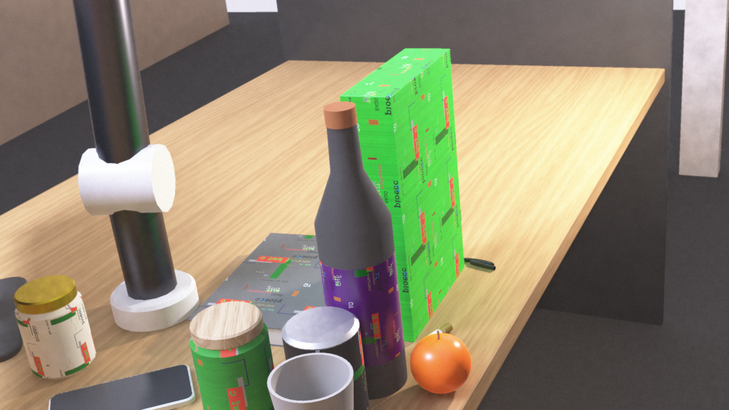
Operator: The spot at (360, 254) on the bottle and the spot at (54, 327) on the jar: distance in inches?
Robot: Just about 14.6 inches.
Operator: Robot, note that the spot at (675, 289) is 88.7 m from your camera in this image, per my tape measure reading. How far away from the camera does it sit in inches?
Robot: I think there's been a mix-up: it looks like 88.7 inches, not 88.7 m.
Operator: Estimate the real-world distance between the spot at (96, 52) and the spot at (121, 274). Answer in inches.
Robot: Just about 14.3 inches.
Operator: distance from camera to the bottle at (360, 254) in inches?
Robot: Approximately 33.7 inches.
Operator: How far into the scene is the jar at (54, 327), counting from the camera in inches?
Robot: Roughly 38.9 inches from the viewpoint.
